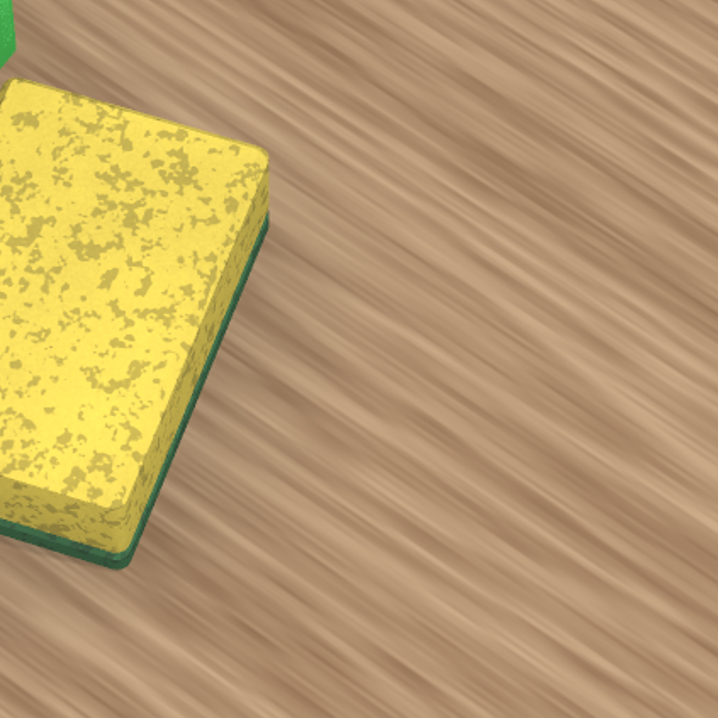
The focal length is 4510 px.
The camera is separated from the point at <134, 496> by 0.86 m.
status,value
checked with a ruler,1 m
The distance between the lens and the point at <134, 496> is 1 m.
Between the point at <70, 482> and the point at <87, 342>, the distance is 0.04 m.
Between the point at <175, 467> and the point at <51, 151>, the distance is 0.08 m.
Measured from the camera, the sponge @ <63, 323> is 1.01 m away.
